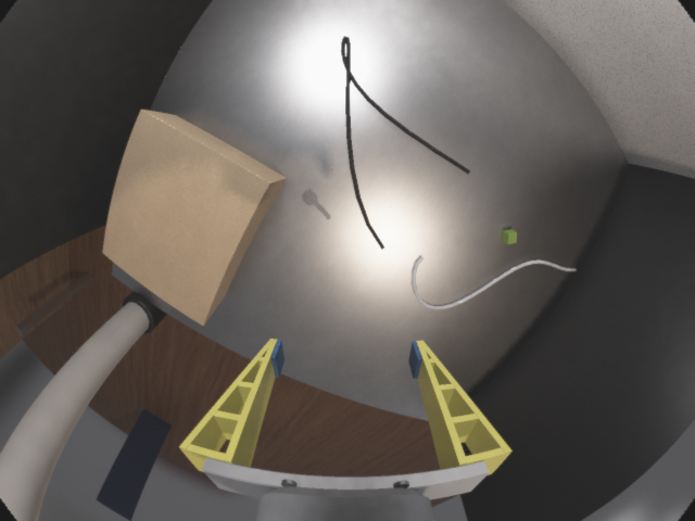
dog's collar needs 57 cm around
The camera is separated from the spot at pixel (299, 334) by 44.4 cm.
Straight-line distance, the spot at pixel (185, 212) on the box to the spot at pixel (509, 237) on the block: 46.9 cm.
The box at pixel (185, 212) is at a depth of 27.2 cm.
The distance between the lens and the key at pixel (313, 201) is 35.6 cm.
